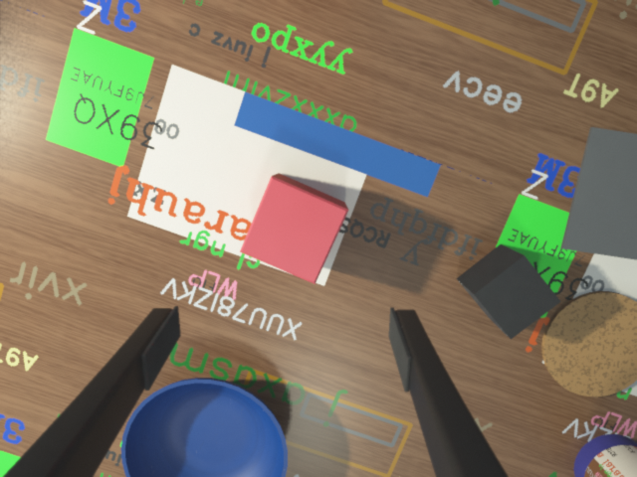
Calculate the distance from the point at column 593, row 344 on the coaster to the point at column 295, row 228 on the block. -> About 25.2 centimeters.
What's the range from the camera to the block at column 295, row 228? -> About 29.5 centimeters.
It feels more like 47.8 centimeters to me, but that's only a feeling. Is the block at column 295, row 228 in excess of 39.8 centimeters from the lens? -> No.
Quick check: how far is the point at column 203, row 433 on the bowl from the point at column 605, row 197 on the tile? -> About 35.7 centimeters.
